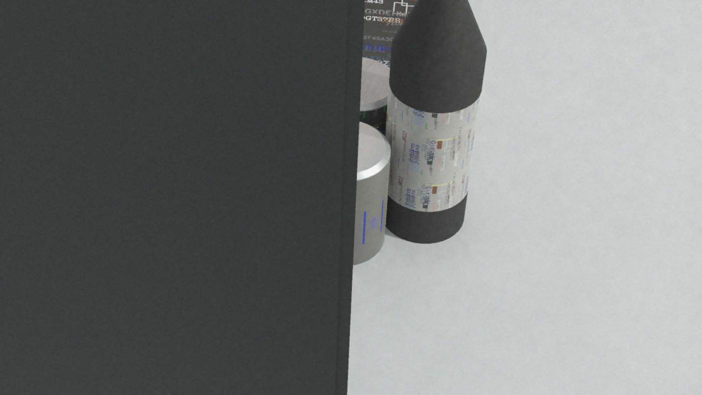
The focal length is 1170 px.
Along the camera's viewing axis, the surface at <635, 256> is 103 cm out.
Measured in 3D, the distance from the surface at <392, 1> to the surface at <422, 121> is 35 cm.
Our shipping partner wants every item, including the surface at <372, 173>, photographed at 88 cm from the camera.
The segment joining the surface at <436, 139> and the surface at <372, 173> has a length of 6 cm.
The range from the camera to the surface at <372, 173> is 94 cm.
